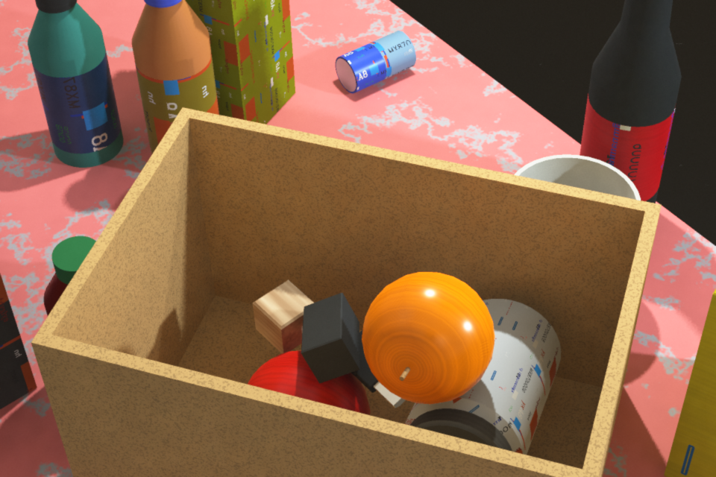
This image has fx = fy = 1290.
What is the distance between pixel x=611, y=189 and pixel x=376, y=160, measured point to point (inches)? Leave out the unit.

8

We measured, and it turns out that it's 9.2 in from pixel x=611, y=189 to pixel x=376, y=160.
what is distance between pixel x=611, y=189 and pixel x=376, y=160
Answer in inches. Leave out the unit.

9.2

